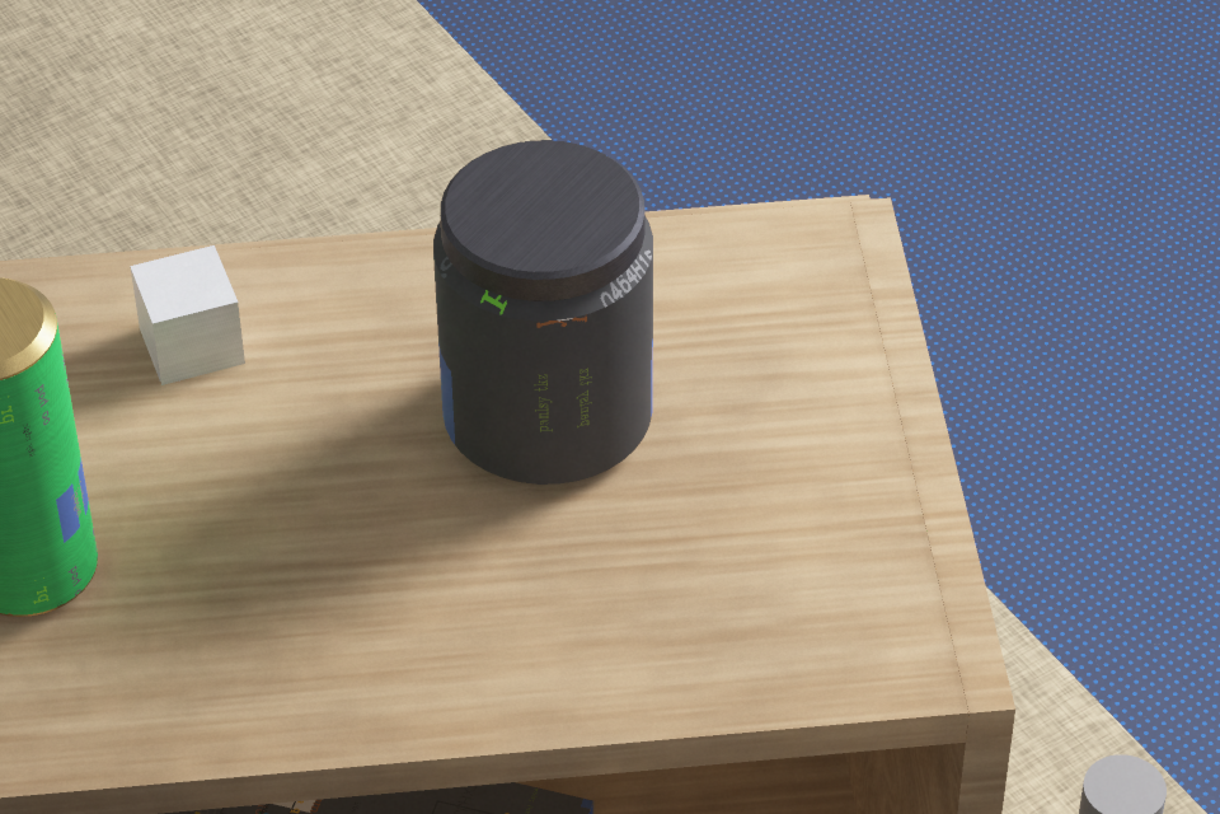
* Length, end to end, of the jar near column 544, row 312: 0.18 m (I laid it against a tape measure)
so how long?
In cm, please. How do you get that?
Actual size ≈ 18.0 cm, as given
No estimate is needed, so the answer is 18.0 cm.
